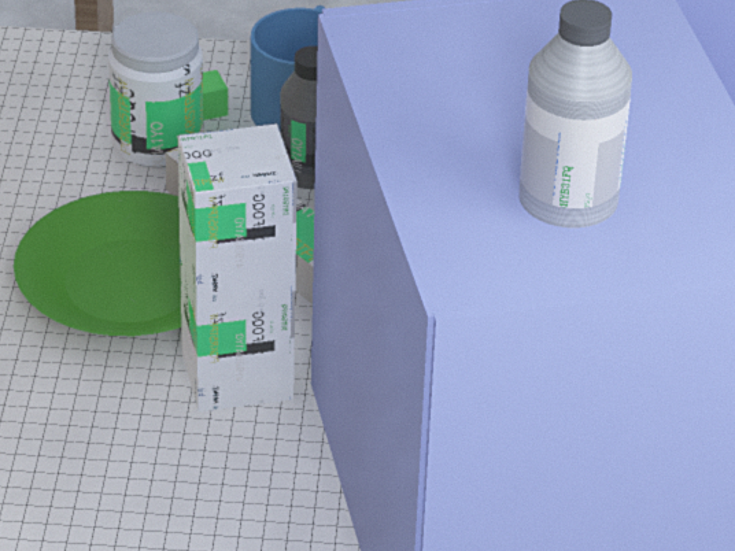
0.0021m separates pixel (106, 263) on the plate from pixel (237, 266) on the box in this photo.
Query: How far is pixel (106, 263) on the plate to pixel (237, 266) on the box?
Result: That 0.0021m doesn't fit this picture. I'd estimate 0.23m.
